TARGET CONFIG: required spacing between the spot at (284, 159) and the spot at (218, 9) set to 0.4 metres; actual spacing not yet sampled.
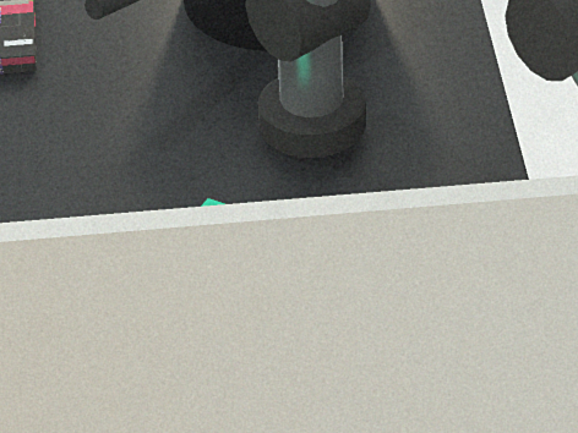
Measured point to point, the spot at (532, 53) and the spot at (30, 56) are 0.6 metres apart.
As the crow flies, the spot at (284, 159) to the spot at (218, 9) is 0.2 metres.
